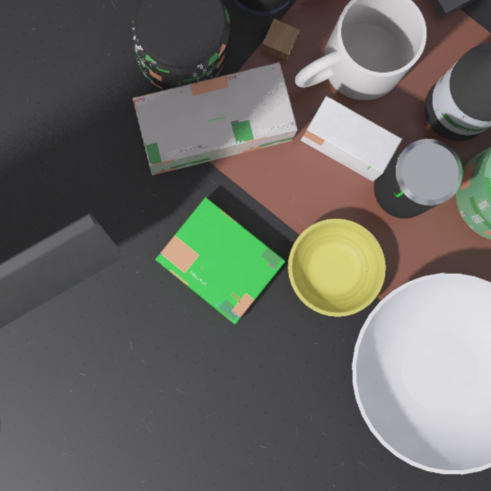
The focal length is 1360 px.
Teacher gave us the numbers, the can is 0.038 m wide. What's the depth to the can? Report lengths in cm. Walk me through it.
Physical span ≈ 3.8 cm, as given
Opposite edges: (403, 150), (431, 207)
Apparent span = √((431 - 403)² + (207 - 150)²) = 64 px
Depth = focal length · physical span / apparent span = 1360 · 3.8 / 64 = 80.8 cm
